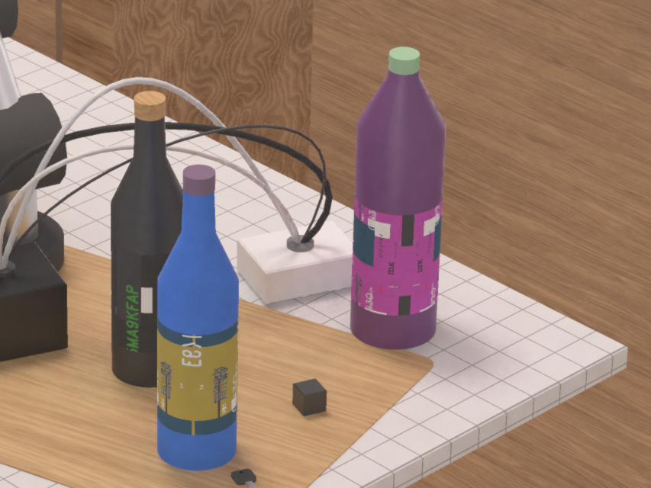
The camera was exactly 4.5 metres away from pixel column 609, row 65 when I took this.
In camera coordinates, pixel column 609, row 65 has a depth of 4.5 metres.
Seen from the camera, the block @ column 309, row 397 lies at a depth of 2.48 metres.
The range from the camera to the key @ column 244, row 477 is 2.41 metres.
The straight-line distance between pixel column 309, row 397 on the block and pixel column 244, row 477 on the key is 0.1 metres.
